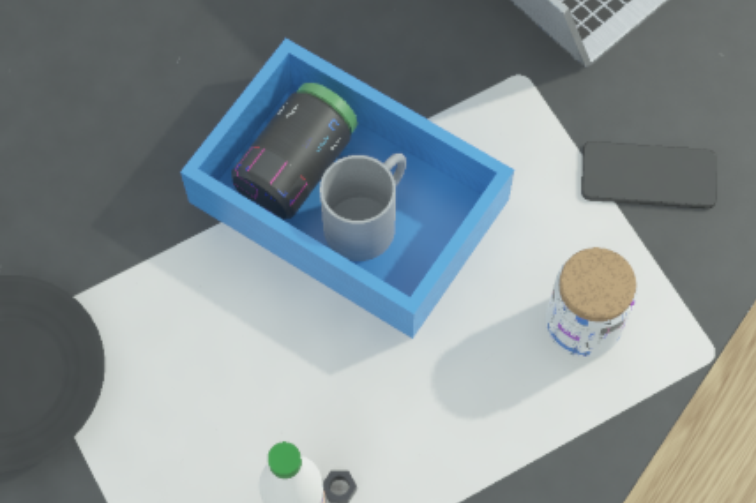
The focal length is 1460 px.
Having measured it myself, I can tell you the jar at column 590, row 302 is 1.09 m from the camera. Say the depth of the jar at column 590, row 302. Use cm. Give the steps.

Distance from the camera = 109.0 cm (your figure)
There's nothing to calculate: the depth is 109.0 cm.
